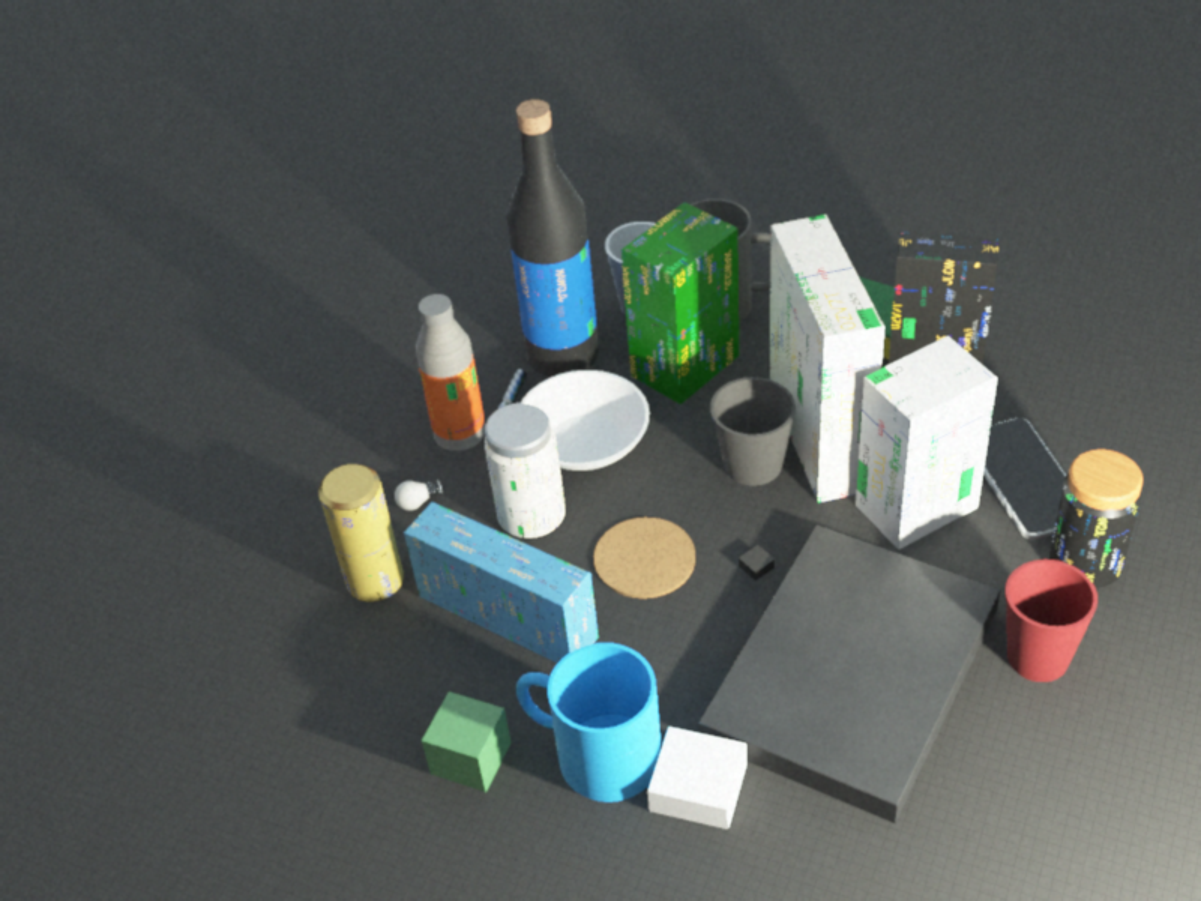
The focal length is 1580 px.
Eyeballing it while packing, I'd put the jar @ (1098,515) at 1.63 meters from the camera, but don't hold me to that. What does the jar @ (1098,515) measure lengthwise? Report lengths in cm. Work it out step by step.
Distance from the camera ~ 134.9 cm
Edges: (1082, 570), (1112, 451)
Apparent span = sqrt((1112 - 1082)**2 + (570 - 451)**2) = 123 px
Actual span = distance from the camera * apparent span / focal length = 134.9 * 123 / 1580 = 10.5 cm
